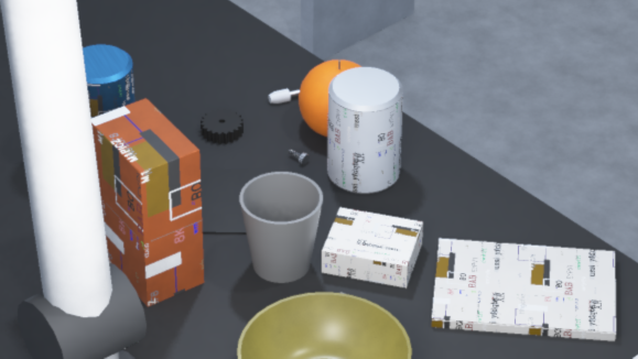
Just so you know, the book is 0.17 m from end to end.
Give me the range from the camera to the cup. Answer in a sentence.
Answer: The depth of the cup is 1.91 m.
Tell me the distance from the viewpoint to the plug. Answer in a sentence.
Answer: Relative to the camera, the plug sits at a depth of 2.19 m.
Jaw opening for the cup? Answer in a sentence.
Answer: The width of the cup is 0.07 m.
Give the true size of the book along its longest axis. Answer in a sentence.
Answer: The longest visible dimension of the book is 0.17 m.
